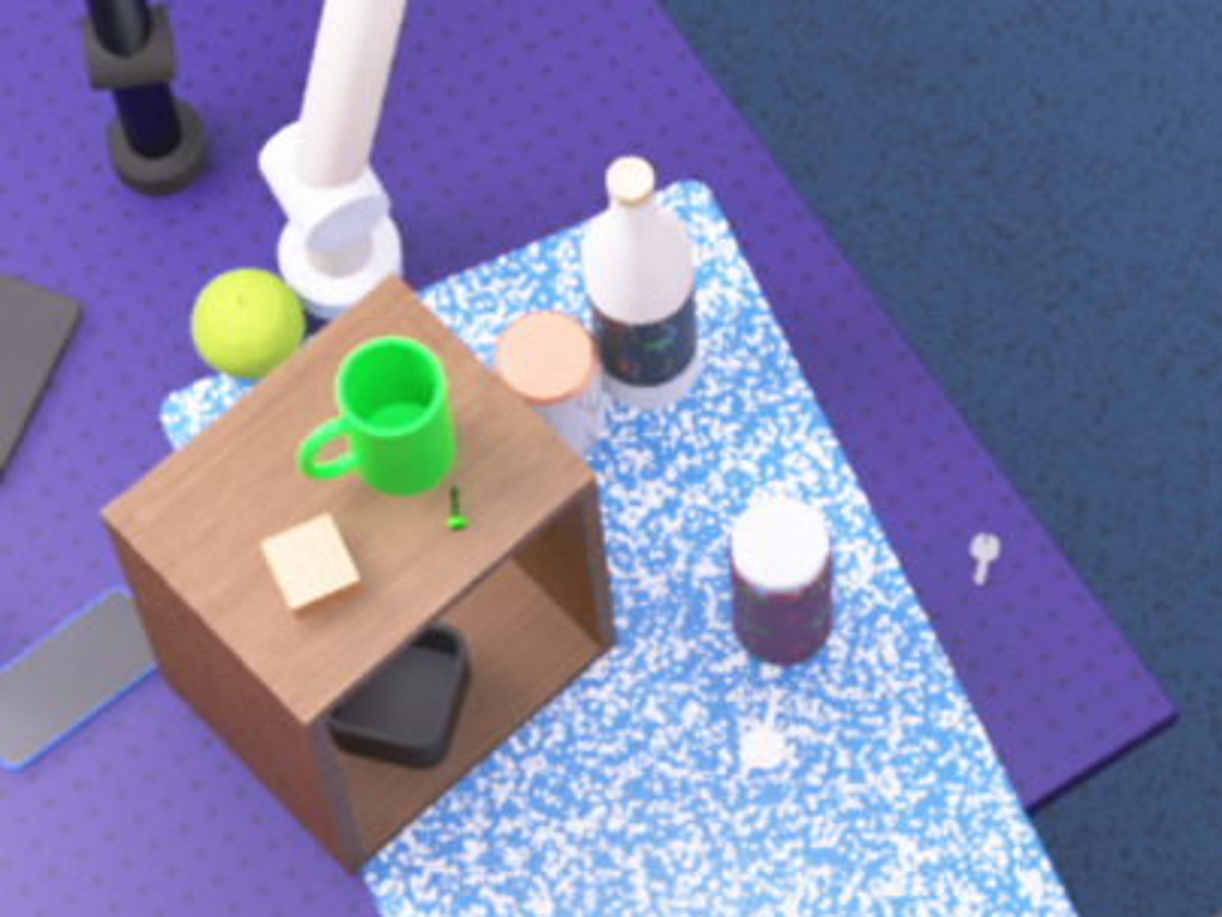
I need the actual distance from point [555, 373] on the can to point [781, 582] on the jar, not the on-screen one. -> 0.24 m
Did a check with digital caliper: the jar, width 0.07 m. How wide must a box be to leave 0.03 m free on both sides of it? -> 0.13 m
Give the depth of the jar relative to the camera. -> 3.37 m
